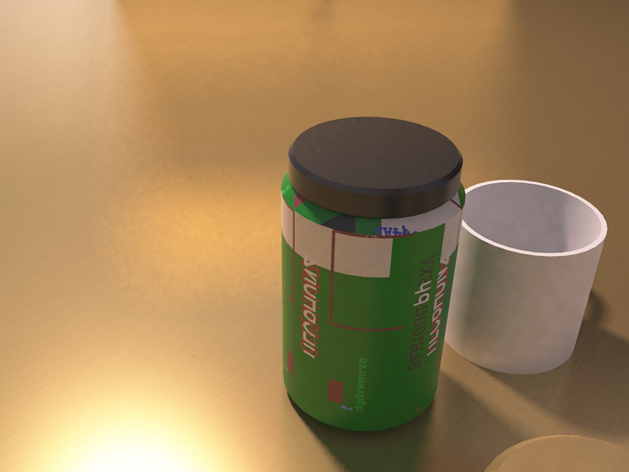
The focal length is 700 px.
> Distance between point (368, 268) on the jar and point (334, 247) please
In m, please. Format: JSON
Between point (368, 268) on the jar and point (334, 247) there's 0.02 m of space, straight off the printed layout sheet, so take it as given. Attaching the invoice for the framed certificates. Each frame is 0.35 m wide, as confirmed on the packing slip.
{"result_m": 0.02}
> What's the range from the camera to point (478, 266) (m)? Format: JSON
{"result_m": 0.442}
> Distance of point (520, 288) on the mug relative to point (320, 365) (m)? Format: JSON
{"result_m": 0.134}
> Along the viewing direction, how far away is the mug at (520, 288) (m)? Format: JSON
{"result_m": 0.433}
